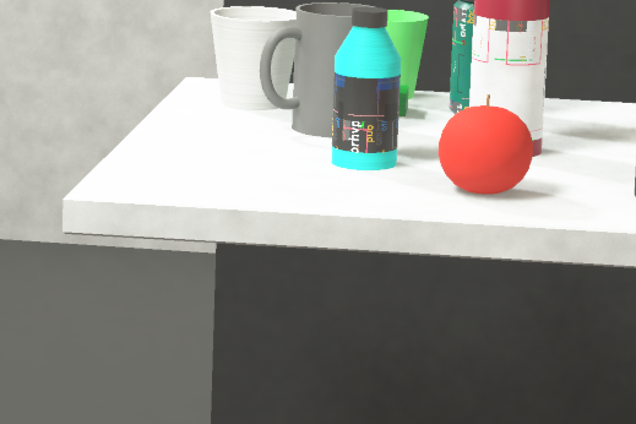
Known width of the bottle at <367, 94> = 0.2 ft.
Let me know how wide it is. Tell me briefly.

0.2 ft wide.

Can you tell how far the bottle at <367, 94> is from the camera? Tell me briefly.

The depth is 8 ft.

